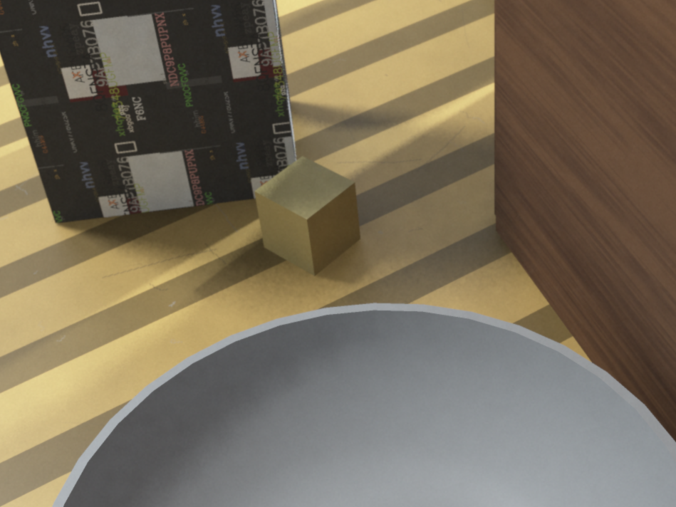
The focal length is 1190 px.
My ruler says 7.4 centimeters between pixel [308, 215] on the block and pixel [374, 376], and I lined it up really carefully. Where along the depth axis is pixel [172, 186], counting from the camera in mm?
approximately 453 millimeters
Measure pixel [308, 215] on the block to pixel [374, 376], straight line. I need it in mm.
74 millimeters
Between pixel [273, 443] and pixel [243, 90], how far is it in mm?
approximately 137 millimeters
